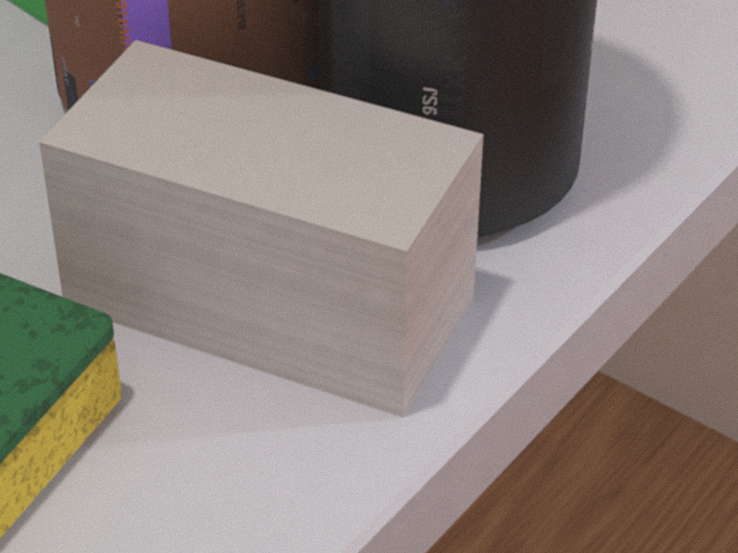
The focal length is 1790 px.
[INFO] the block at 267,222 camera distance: 0.391 m
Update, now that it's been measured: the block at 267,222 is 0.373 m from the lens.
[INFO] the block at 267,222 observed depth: 0.373 m
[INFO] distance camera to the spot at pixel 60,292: 0.424 m
